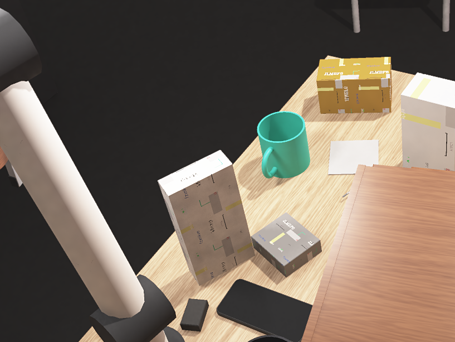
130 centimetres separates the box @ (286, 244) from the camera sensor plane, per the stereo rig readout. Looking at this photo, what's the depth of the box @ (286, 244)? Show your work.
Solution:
Distance from the camera ≈ 130.0 cm (given)
Answer: 130.0 cm
